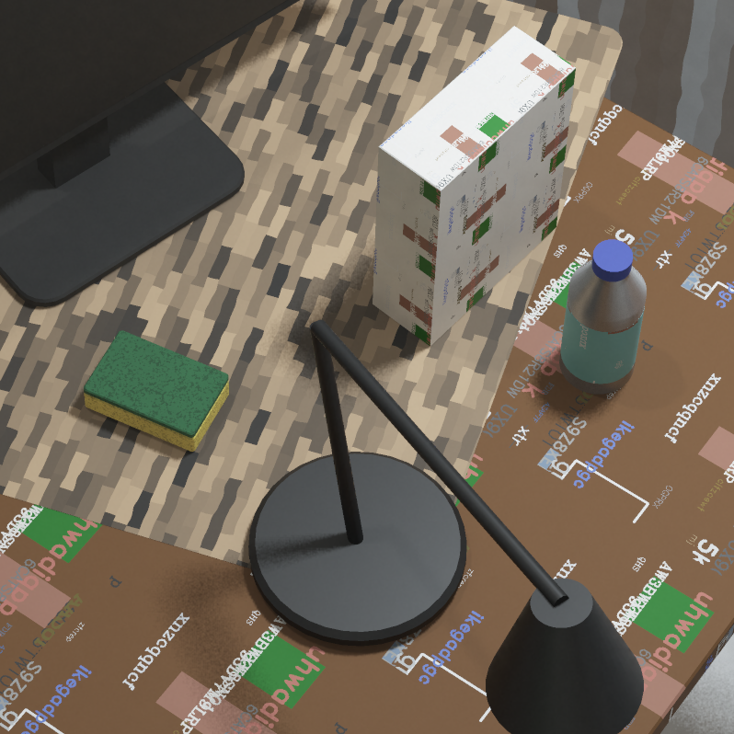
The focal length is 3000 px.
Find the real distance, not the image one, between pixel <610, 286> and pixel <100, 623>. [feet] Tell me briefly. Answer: Straight line: 1.5 ft.
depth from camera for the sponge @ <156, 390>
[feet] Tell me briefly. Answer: 7.6 ft, roughly.
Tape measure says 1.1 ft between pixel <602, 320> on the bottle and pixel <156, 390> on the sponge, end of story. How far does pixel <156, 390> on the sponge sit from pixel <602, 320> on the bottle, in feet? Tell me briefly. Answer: From what you told me, 1.1 ft.
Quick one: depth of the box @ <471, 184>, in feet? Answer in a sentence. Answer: That's 7.1 ft.
